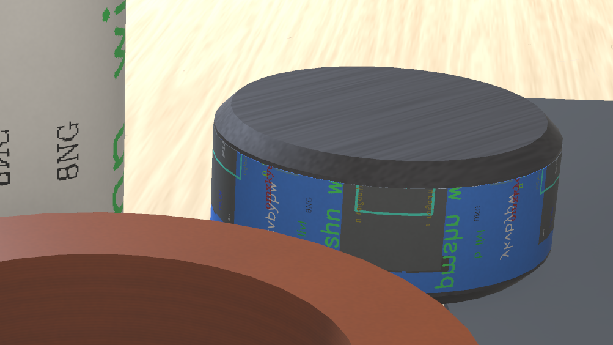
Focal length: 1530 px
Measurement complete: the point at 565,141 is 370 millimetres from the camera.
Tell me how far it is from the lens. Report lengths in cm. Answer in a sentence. The camera is 37 centimeters from the point at 565,141.
